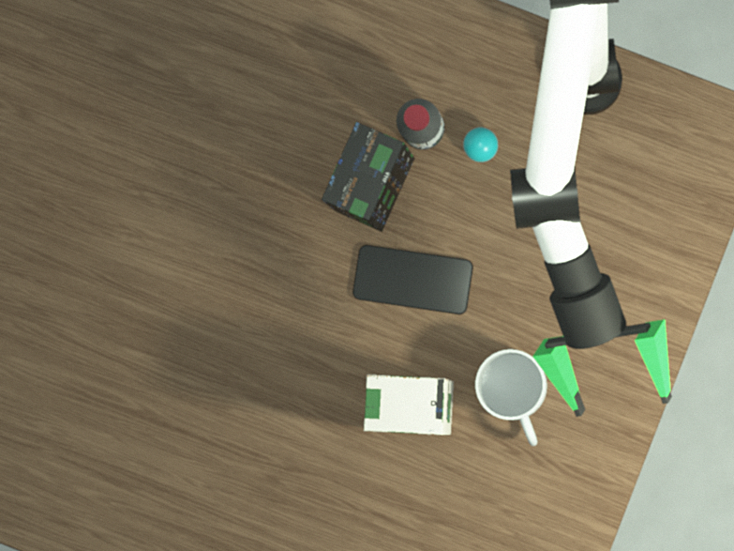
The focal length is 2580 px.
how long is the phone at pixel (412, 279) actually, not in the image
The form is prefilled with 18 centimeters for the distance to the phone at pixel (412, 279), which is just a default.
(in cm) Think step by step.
Depth ≈ 318.4 cm
Opposite edges: (355, 271), (469, 288)
Size in the image = √((469 − 355)² + (288 − 271)²) = 115 px
True size = depth × size in the image ÷ focal length = 318.4 × 115 ÷ 2580 = 14.2 cm
